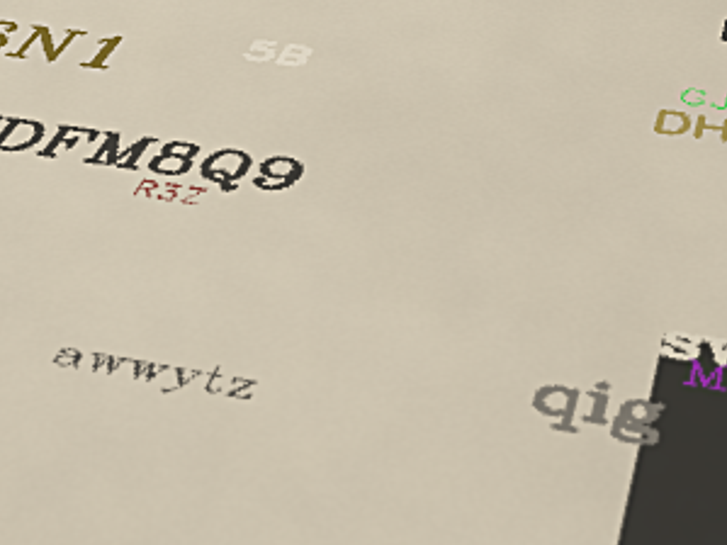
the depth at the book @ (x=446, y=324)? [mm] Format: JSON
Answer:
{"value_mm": 203}
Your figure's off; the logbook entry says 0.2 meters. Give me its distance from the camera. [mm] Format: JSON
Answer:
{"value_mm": 200}
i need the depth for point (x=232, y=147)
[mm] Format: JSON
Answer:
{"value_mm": 231}
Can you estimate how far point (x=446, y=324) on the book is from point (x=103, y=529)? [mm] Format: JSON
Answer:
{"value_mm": 48}
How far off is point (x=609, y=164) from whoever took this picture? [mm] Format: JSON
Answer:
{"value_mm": 227}
